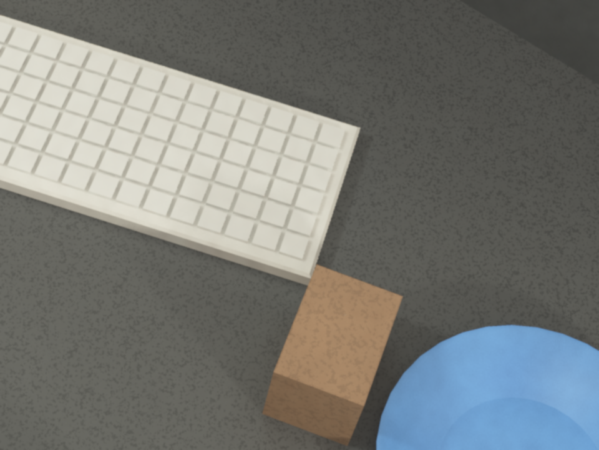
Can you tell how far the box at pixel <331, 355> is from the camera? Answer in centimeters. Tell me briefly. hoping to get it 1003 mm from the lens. 85.4 cm from the camera.
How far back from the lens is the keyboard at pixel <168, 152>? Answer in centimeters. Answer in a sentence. That's 96.9 cm.
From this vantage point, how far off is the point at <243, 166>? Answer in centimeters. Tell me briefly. Roughly 97.4 cm from the viewpoint.
